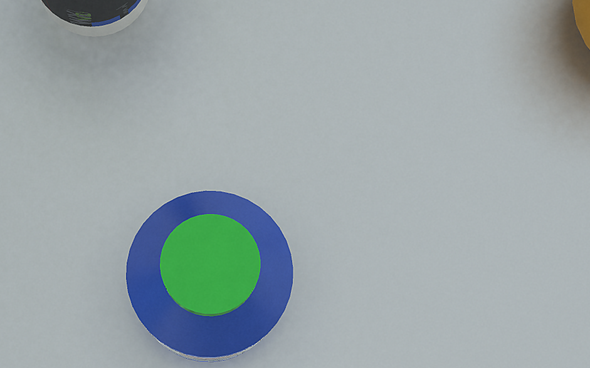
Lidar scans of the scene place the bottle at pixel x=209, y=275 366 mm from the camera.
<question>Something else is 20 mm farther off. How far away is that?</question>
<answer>386 mm</answer>
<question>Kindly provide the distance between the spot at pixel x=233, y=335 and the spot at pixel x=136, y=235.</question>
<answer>~40 mm</answer>
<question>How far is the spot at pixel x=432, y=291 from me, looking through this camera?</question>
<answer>~466 mm</answer>
